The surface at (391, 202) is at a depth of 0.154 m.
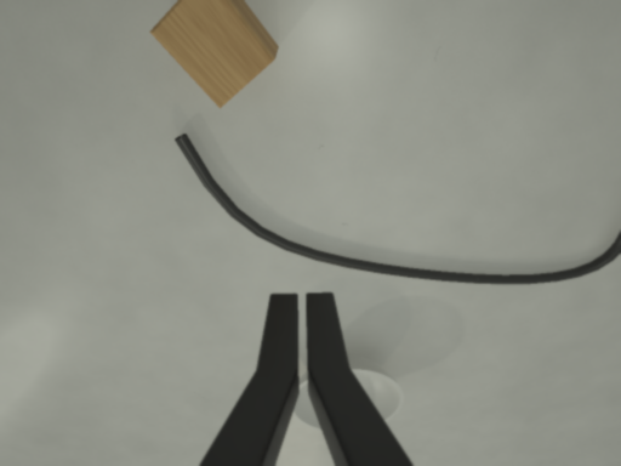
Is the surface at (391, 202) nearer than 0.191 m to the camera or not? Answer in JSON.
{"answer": true}
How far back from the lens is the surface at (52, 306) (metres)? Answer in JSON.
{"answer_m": 0.184}
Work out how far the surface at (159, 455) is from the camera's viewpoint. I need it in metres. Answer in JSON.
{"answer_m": 0.277}
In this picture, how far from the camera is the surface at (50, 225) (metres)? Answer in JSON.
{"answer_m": 0.156}
